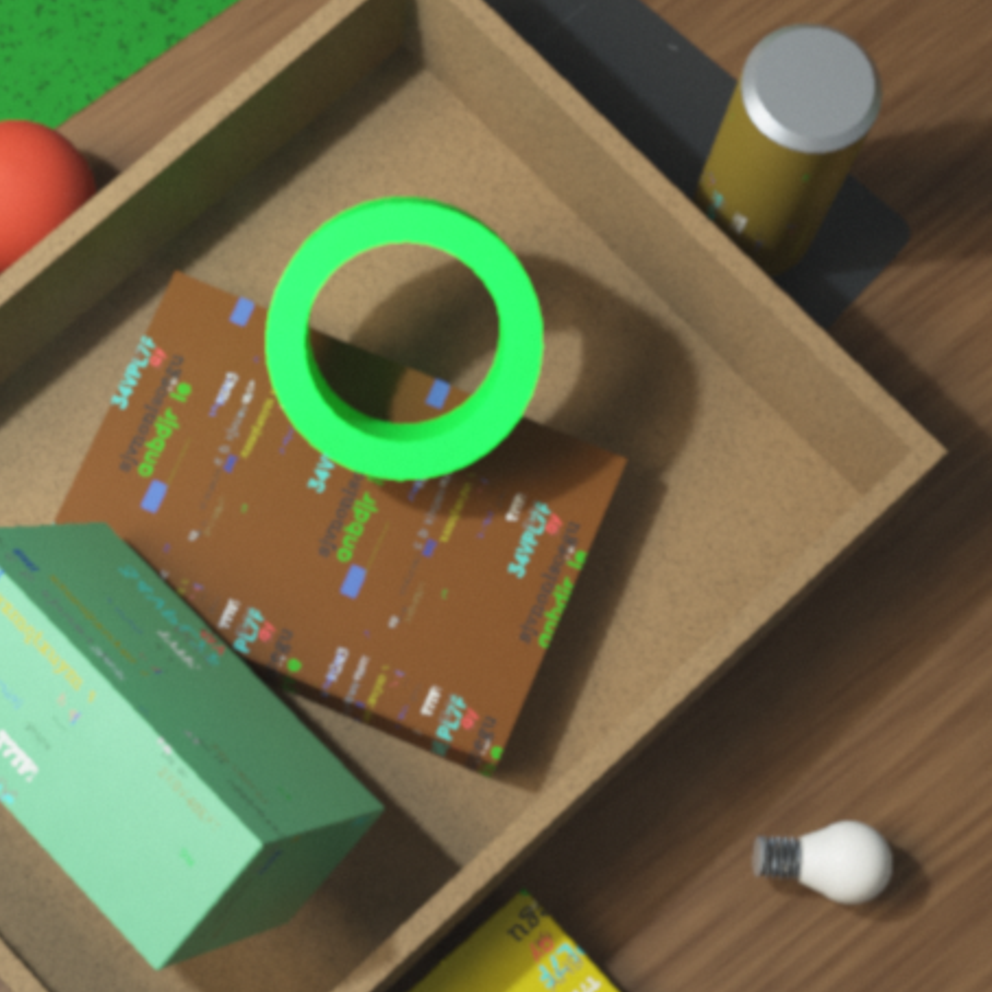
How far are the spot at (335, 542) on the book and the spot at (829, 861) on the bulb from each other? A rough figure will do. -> 0.23 m.
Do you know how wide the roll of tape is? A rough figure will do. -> 0.1 m.
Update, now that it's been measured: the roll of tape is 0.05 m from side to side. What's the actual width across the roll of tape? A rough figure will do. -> 0.05 m.
